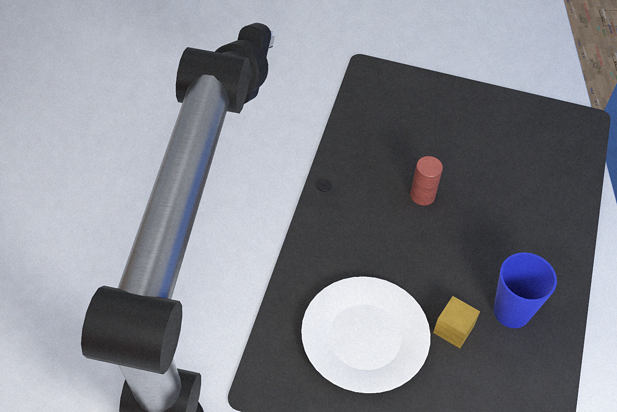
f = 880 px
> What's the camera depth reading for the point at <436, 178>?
50.2 inches.
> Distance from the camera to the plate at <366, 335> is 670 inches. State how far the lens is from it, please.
670 inches can't be right. It looks like about 47 inches.
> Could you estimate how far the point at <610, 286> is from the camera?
49.6 inches.
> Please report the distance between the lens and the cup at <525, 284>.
47.7 inches.
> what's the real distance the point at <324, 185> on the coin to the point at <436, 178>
6.8 inches.
